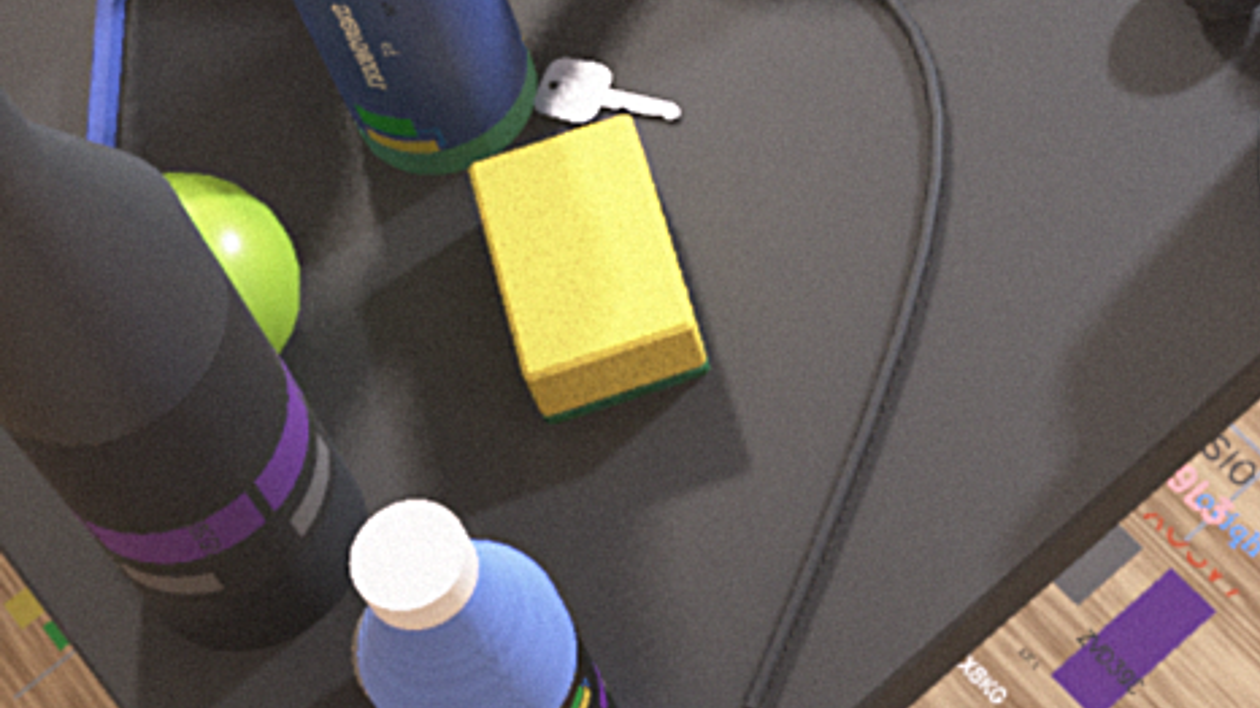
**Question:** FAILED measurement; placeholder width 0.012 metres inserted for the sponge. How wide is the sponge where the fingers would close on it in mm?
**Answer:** 56mm

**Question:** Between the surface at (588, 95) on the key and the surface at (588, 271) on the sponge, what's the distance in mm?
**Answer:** 97mm

